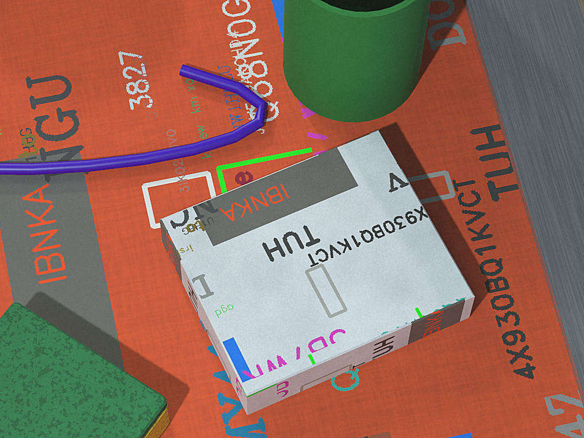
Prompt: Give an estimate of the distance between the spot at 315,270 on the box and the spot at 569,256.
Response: Estimated: 12.4 cm.

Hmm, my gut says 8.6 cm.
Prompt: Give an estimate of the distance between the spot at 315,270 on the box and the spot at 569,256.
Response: Straight line: 12.4 cm.

